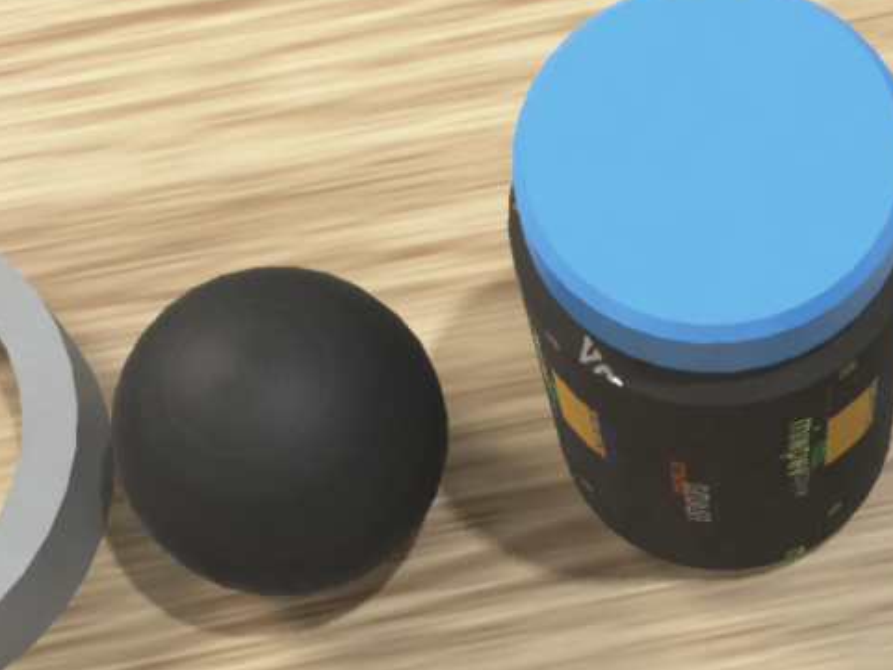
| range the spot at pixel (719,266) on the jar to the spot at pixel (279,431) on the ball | 9.2 centimetres |
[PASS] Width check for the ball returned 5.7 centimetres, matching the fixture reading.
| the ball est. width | 5.7 centimetres |
